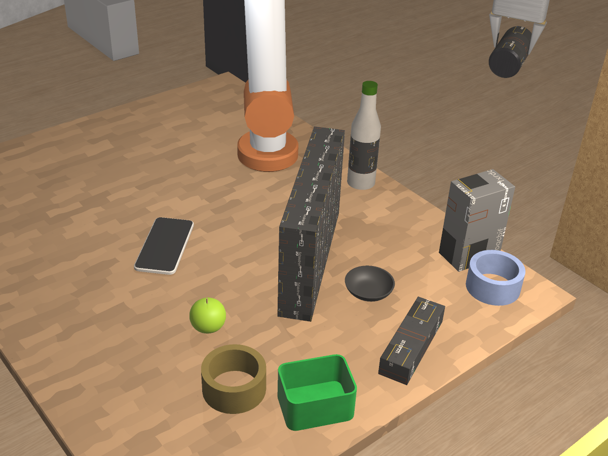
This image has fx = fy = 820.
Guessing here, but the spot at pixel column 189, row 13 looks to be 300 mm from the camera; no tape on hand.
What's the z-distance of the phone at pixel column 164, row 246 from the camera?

1535 mm

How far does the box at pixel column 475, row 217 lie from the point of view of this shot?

1449 mm

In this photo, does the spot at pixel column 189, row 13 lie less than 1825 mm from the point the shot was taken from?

nope

